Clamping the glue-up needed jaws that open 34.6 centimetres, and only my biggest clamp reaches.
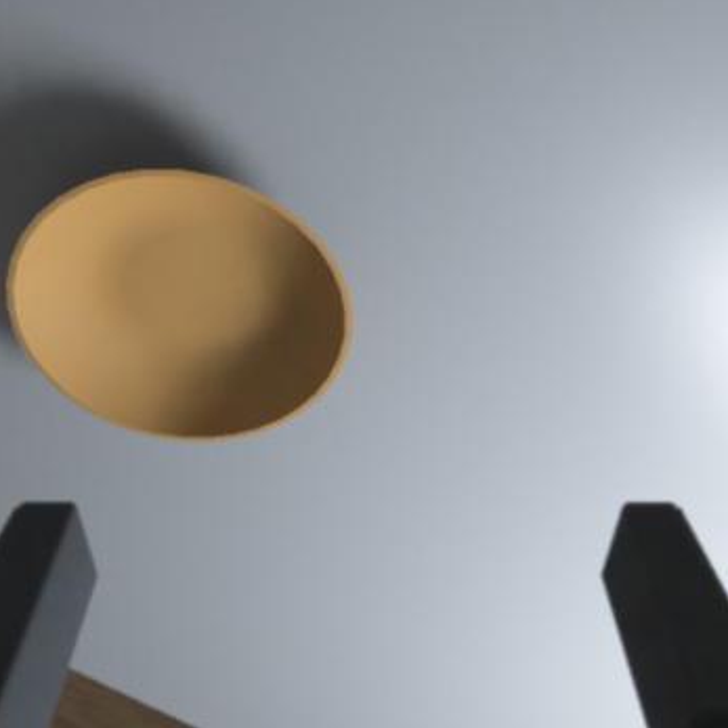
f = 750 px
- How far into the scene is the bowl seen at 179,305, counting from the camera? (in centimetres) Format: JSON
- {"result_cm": 37.7}
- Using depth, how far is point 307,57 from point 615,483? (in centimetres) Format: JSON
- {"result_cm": 32.1}
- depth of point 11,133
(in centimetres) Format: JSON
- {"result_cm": 32.1}
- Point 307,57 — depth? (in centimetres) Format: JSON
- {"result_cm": 30.1}
